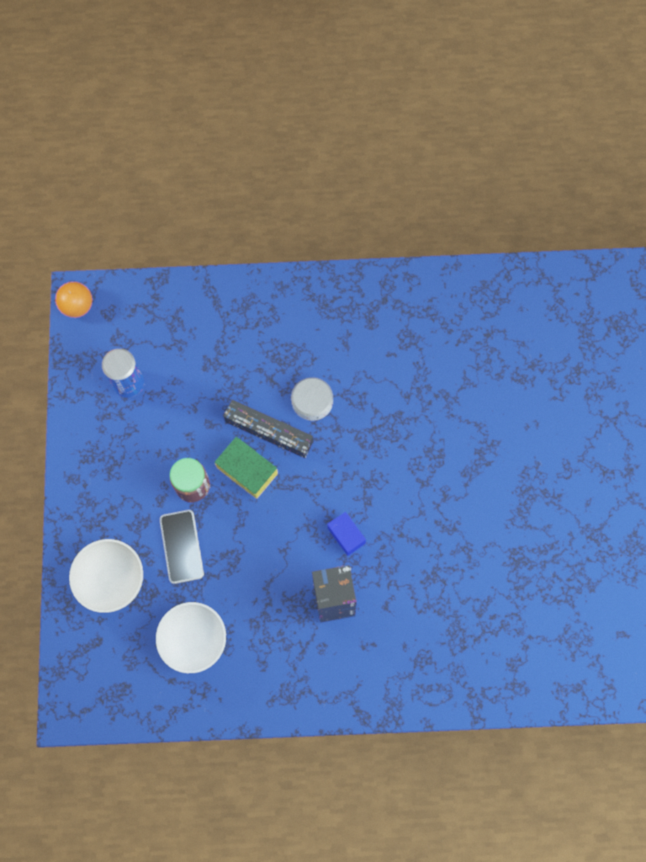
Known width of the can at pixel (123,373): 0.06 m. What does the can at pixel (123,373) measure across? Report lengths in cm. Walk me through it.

Real span = 6.0 cm (from the question)
Answer: 6.0 cm
